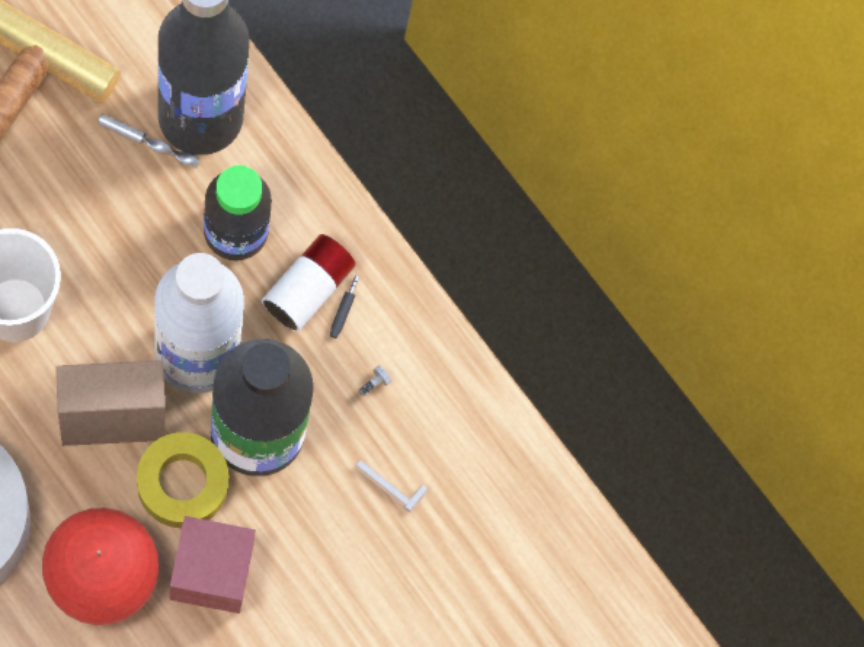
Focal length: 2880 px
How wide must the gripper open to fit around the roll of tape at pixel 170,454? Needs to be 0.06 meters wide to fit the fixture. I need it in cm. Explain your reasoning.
Distance from the camera ~ 190.4 cm
Edges: (137, 479), (227, 479)
Size in pixels = 227 - 137 = 90 px
Actual size = distance from the camera * size in pixels / focal length = 190.4 * 90 / 2880 = 6.0 cm
